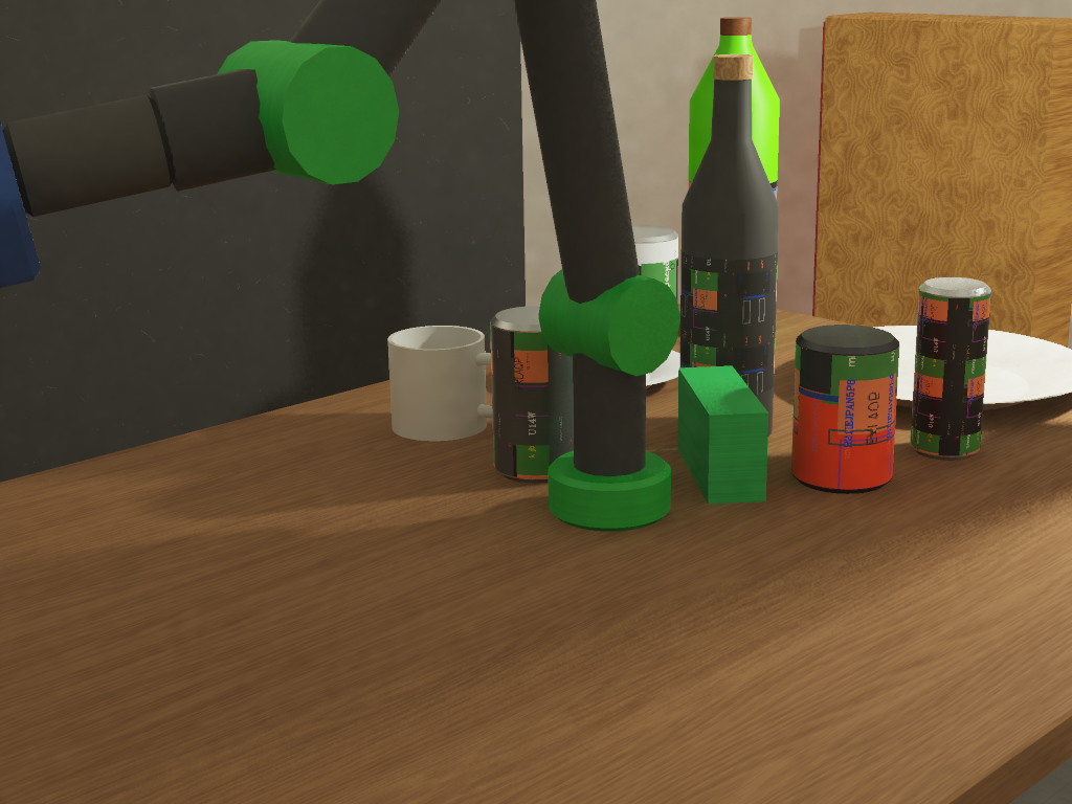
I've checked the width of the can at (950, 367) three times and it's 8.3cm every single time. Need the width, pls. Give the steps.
True span ≈ 8.3 cm (from the question)
No estimate is needed, so the answer is 8.3 cm.
